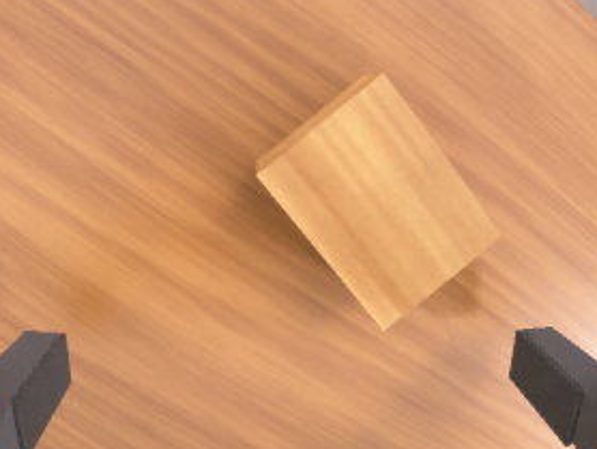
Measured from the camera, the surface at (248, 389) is 146 mm away.
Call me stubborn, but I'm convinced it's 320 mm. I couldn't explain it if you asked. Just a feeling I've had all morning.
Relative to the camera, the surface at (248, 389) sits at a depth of 146 mm.
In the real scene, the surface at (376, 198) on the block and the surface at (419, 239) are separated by 12 mm, point to point.
